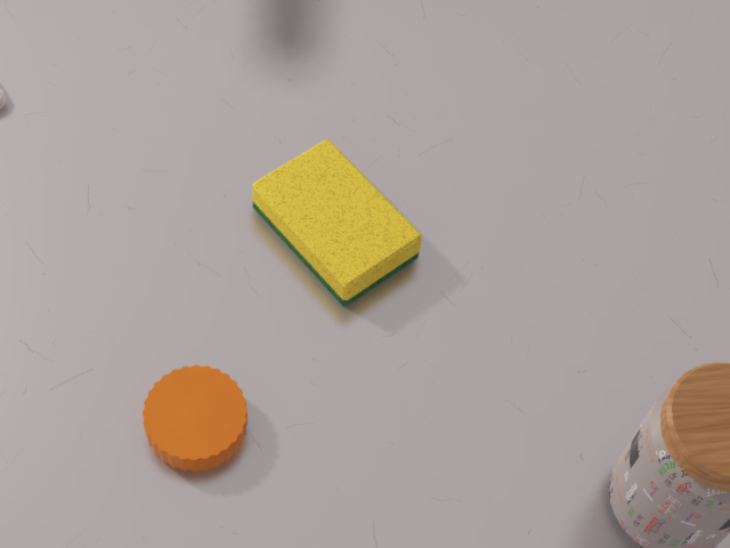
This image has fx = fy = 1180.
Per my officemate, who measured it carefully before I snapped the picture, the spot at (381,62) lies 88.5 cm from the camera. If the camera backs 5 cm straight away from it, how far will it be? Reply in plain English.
That comes to 93.5 cm.

